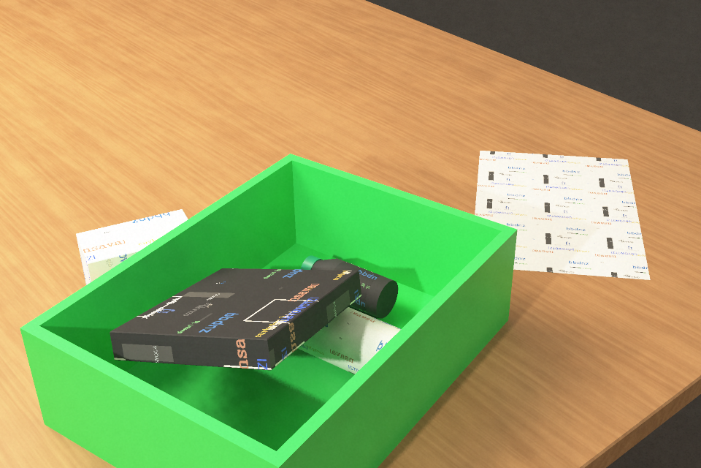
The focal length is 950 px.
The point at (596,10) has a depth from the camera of 4045 mm.
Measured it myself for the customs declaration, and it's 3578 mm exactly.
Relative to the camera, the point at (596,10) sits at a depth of 3578 mm.
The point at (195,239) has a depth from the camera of 902 mm.
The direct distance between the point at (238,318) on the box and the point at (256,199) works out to 232 mm.
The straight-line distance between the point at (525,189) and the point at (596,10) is 2651 mm.
